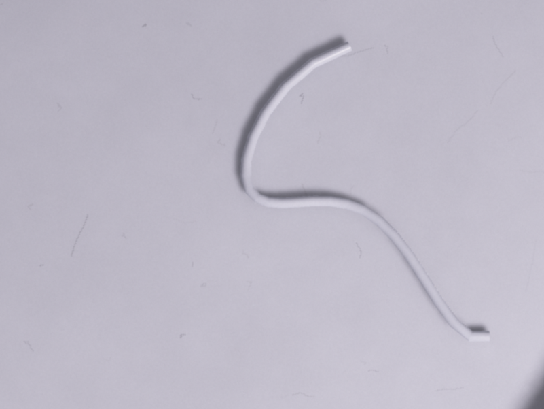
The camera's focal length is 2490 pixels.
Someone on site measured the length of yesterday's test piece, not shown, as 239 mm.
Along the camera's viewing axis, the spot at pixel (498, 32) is 870 mm out.
